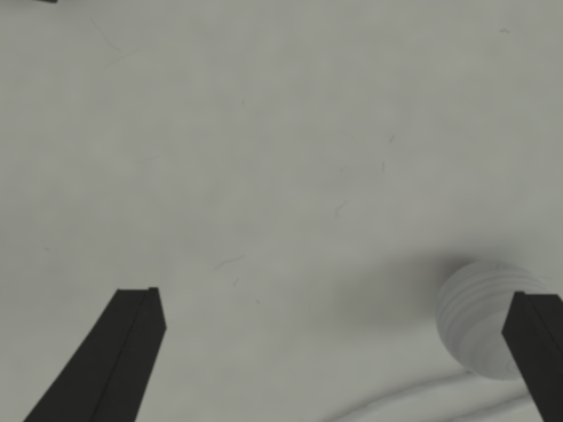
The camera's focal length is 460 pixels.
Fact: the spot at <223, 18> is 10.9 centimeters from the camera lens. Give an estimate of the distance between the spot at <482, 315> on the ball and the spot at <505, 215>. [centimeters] 3.4 centimeters
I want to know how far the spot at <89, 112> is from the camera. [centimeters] 12.2 centimeters
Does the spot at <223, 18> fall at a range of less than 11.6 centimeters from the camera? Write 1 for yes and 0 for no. 1
